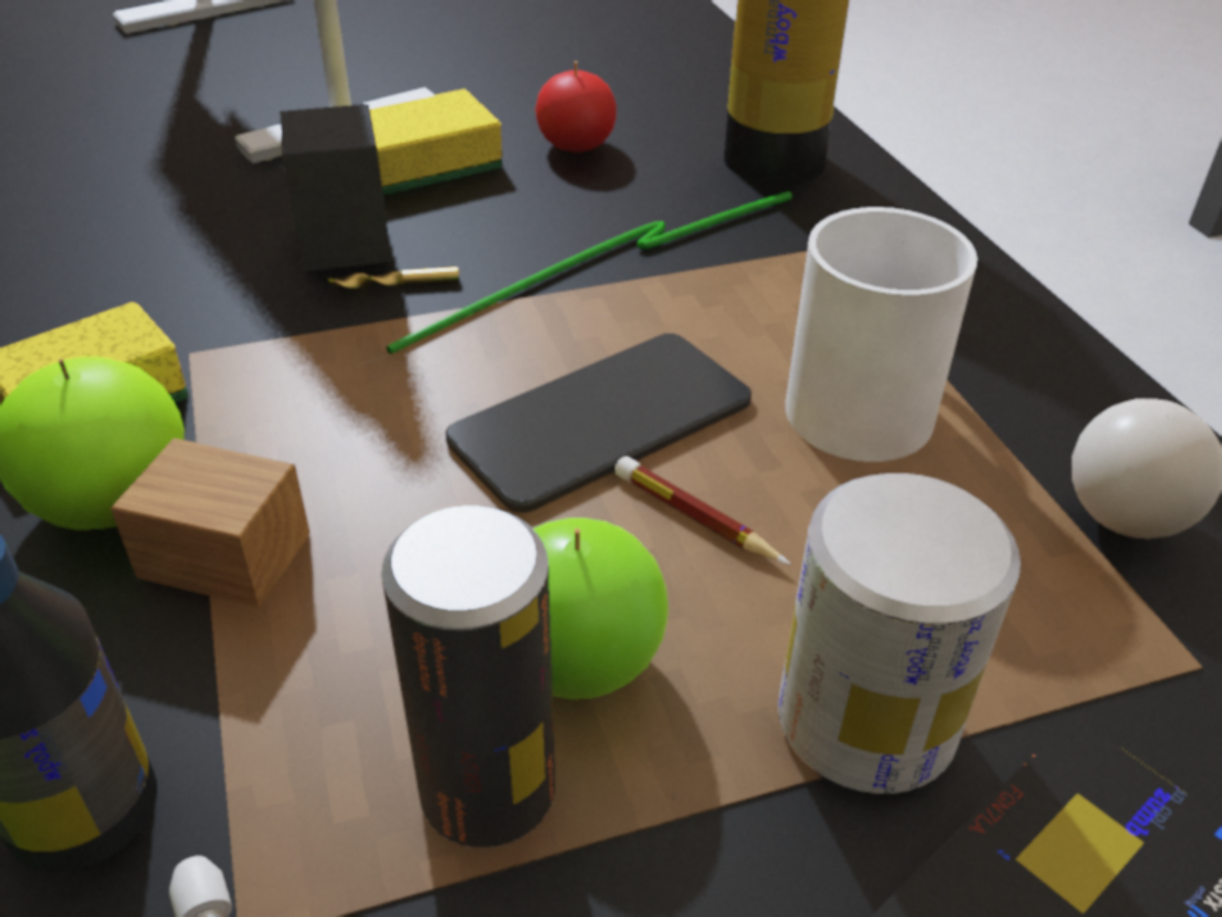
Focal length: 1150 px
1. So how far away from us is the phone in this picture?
24.2 in
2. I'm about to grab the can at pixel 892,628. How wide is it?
2.8 in
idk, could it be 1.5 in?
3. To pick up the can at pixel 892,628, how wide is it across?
2.8 in
